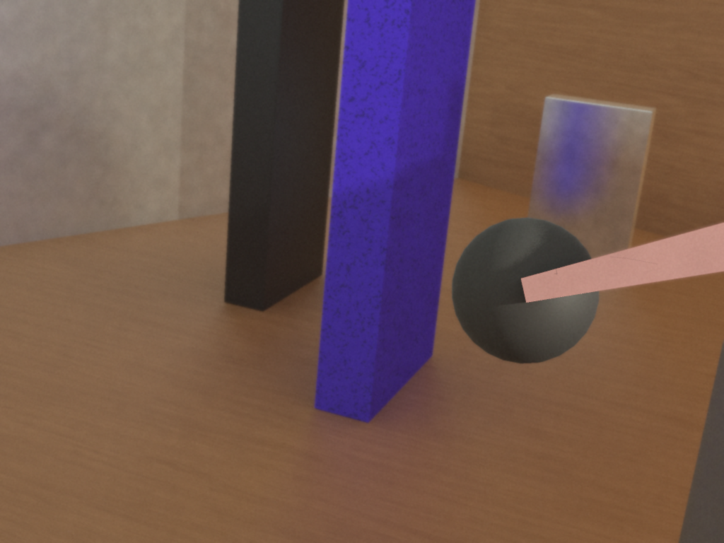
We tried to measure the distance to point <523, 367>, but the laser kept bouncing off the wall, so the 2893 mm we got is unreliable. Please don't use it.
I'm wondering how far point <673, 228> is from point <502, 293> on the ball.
Taking depth into account, point <502, 293> on the ball and point <673, 228> are 4180 mm apart.

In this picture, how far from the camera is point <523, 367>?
Point <523, 367> sits 2743 mm from the camera.

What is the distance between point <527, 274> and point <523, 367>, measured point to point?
A string stretched from point <527, 274> to point <523, 367> would measure 2499 mm.

